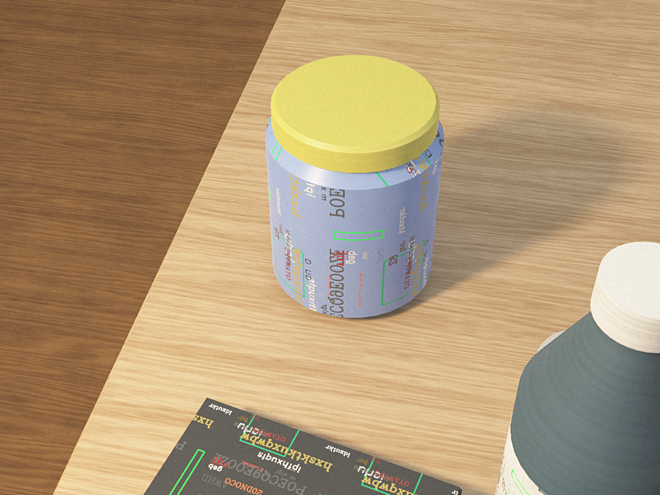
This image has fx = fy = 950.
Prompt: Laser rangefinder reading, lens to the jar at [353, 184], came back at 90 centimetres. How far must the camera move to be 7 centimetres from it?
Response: That would be 83 centimetres.

